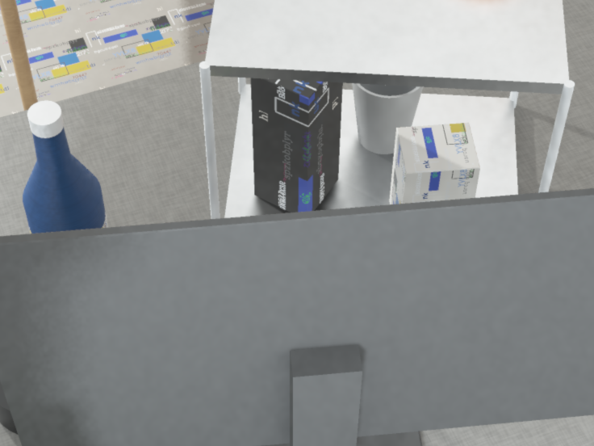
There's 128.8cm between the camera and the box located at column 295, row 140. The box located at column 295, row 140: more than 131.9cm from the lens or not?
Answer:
Nope
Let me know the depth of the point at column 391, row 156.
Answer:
143.2cm
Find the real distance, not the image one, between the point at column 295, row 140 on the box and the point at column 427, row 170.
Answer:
13.4cm
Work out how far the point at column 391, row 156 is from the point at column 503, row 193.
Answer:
13cm
